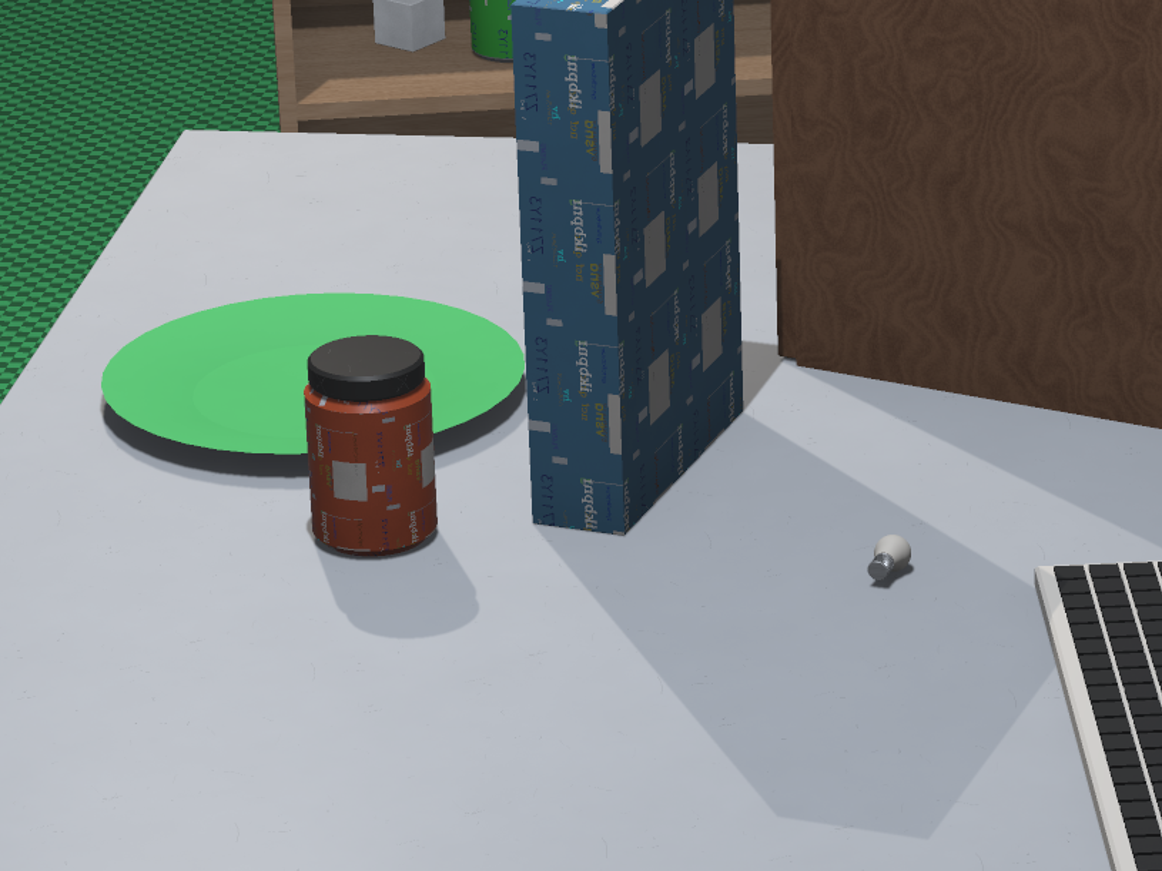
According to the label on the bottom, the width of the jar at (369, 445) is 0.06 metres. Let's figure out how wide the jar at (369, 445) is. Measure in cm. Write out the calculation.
Real size = 6.0 cm, as given
Answer: 6.0 cm
